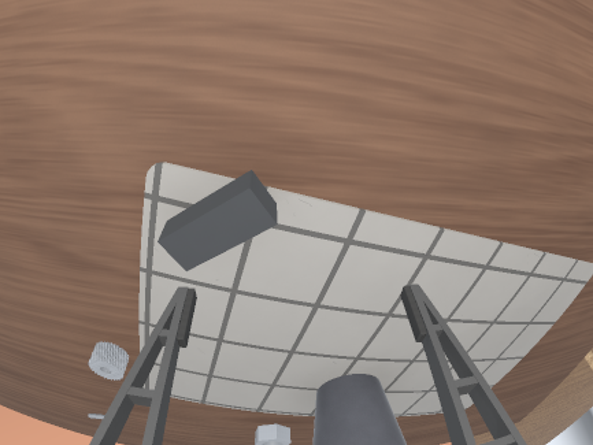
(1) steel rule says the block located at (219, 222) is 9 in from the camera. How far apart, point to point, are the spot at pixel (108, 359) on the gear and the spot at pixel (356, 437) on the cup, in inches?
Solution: ~11.2 in.
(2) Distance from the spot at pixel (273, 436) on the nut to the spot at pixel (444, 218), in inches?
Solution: ~16.2 in.
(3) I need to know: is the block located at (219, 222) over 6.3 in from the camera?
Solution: Yes.
